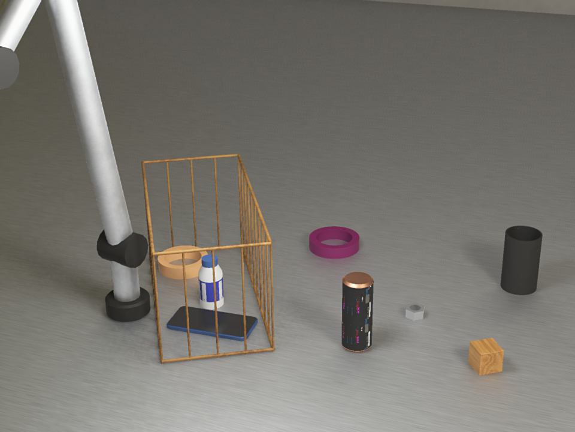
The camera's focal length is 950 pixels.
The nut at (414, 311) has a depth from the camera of 175 cm.
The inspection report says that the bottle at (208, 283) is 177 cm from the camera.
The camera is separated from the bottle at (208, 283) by 177 cm.
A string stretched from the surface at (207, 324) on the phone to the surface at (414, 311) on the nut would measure 38 cm.
